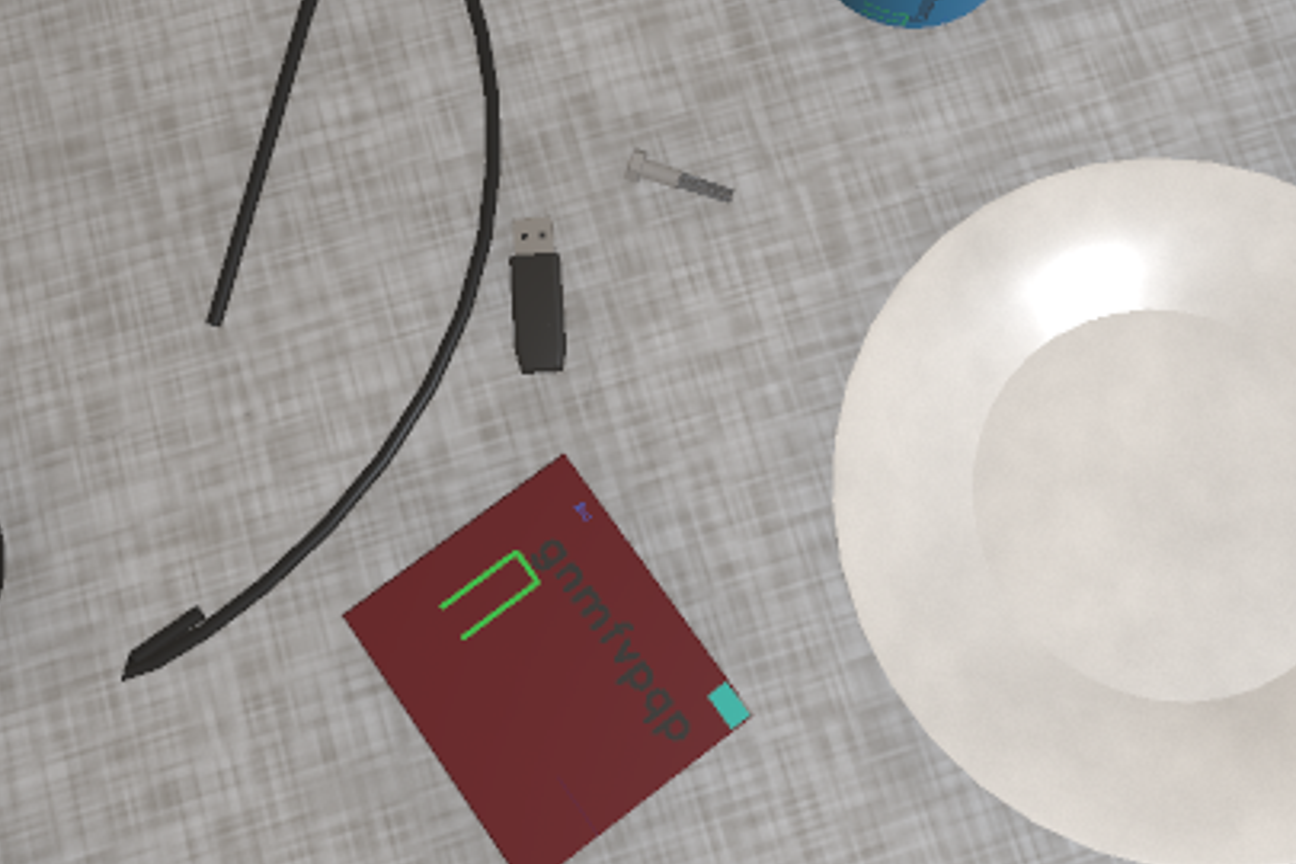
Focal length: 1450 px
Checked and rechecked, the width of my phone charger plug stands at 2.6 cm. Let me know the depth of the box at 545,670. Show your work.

True size ~ 7.3 cm
Opposite edges: (436, 750), (662, 587)
Apparent size = sqrt((662 - 436)**2 + (750 - 587)**2) = 279 px
Distance from the camera = focal length * true size / apparent size = 1450 * 7.3 / 279 = 37.9 cm
